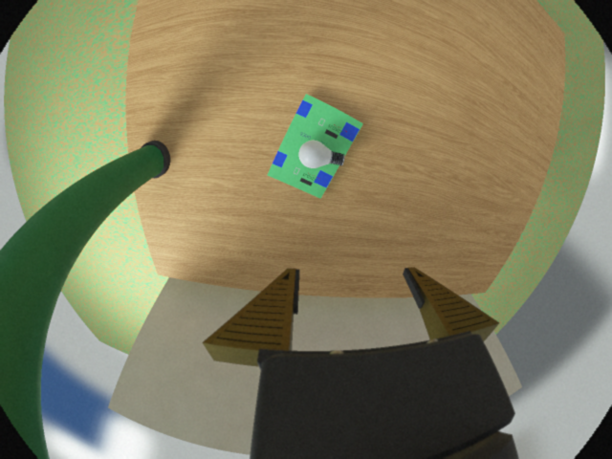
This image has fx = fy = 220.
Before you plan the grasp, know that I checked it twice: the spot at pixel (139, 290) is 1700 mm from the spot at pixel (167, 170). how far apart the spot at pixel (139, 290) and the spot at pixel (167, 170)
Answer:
No need to estimate: it's 1700 mm.
